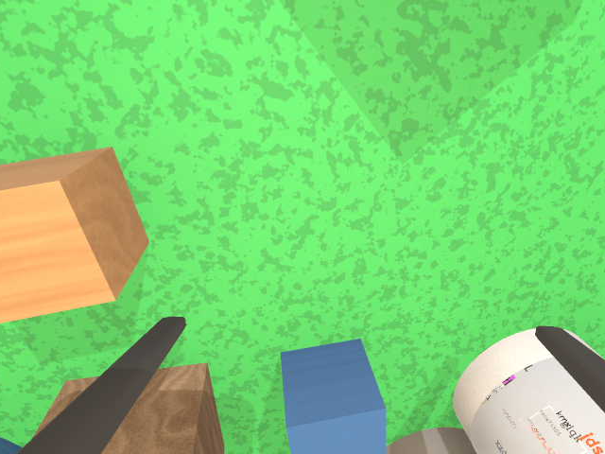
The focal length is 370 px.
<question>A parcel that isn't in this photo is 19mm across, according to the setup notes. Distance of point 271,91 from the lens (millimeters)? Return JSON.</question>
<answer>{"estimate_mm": 98}</answer>
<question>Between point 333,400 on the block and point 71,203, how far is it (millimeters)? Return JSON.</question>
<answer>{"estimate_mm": 91}</answer>
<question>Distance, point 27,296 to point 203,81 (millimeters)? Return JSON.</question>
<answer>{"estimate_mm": 64}</answer>
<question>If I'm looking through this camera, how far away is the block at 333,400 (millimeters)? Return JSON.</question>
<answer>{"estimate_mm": 116}</answer>
